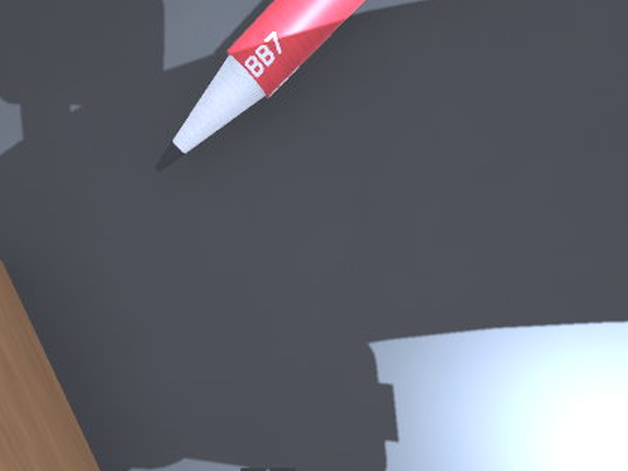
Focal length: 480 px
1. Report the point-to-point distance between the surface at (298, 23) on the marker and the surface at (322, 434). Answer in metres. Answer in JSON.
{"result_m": 0.115}
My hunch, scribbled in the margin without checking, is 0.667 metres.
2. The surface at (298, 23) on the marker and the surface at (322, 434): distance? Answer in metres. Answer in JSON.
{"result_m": 0.115}
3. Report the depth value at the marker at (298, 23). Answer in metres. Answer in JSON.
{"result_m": 0.131}
